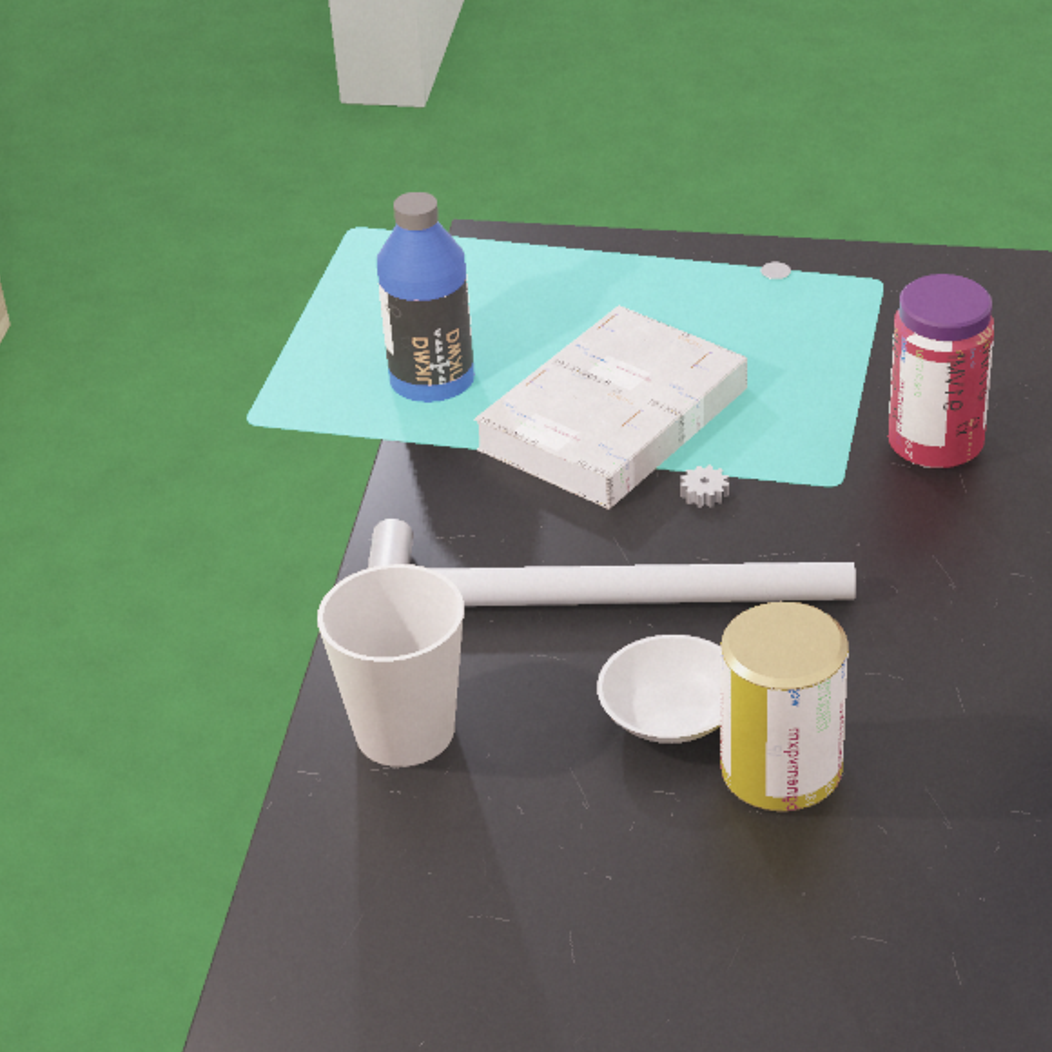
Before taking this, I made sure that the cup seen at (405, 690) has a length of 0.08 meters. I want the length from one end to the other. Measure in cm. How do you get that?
Actual size = 8.0 cm (from the question)
Answer: 8.0 cm
